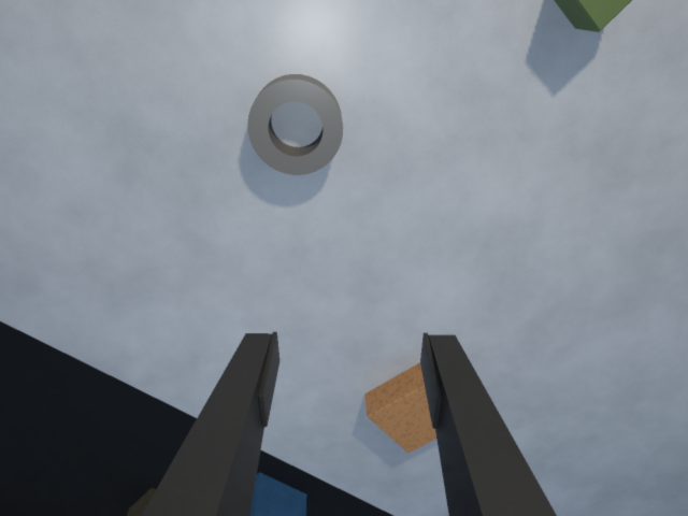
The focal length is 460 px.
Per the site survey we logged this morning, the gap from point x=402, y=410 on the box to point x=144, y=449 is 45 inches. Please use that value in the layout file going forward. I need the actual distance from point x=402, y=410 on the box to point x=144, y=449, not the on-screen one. 45 inches
